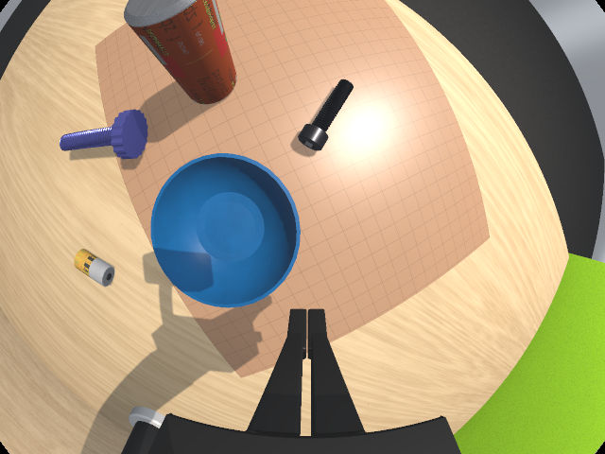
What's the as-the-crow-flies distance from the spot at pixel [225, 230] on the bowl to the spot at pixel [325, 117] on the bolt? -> Roughly 5.5 inches.
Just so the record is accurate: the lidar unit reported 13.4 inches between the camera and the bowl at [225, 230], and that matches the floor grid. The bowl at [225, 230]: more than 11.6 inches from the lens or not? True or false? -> True.
